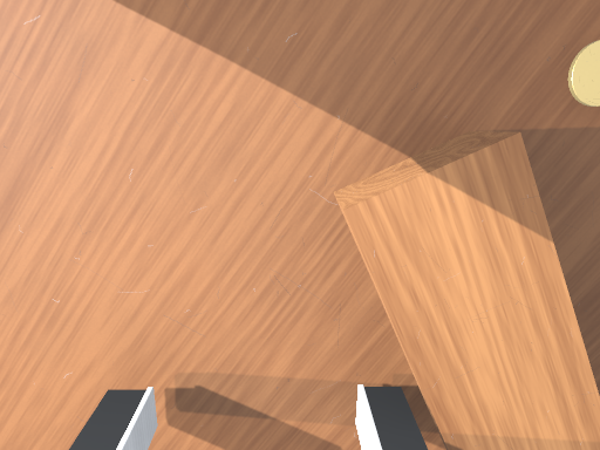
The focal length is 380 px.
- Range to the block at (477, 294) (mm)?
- Approx. 109 millimetres
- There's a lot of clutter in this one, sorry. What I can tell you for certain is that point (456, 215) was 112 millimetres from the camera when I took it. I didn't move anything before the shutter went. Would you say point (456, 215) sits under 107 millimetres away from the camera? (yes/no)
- No
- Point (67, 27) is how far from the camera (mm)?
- Approx. 128 millimetres
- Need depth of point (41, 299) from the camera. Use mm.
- Approx. 153 millimetres
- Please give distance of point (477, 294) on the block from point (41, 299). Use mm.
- Approx. 164 millimetres
